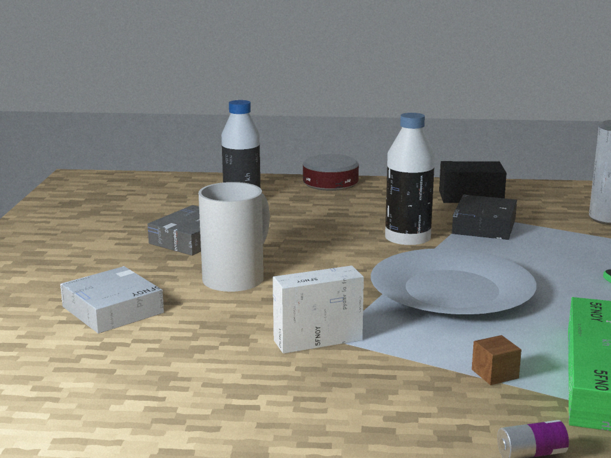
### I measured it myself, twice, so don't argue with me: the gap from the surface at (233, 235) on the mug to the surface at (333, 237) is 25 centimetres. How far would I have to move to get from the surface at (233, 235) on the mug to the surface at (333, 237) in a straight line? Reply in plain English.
The surface at (233, 235) on the mug and the surface at (333, 237) are 25 centimetres apart.

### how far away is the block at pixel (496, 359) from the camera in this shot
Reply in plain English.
The block at pixel (496, 359) sits 96 centimetres from the camera.

